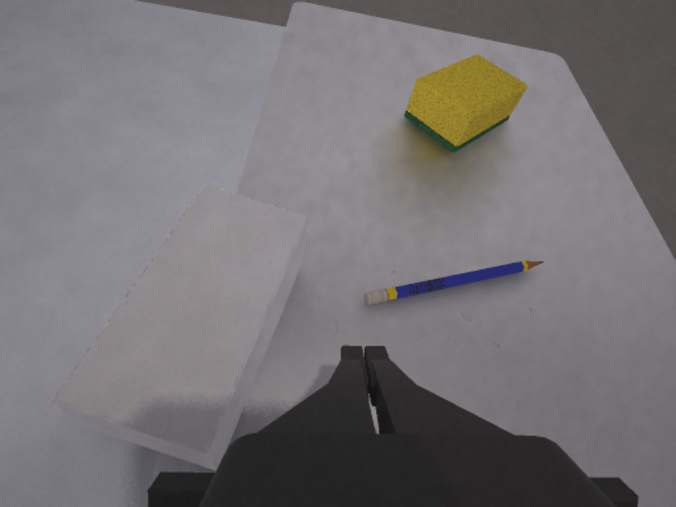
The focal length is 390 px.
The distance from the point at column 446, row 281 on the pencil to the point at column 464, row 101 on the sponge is 17.1 cm.
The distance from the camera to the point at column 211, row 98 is 34.6 cm.
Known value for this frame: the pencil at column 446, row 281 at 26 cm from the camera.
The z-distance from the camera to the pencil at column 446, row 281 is 26 cm.
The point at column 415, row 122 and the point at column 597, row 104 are 187.5 cm apart.
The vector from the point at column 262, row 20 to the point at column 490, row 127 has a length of 169.9 cm.
